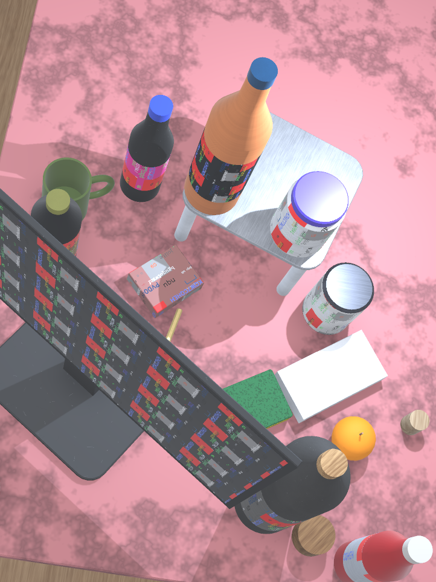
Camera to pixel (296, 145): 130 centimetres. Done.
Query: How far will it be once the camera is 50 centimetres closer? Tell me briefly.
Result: That would be 80 centimetres.
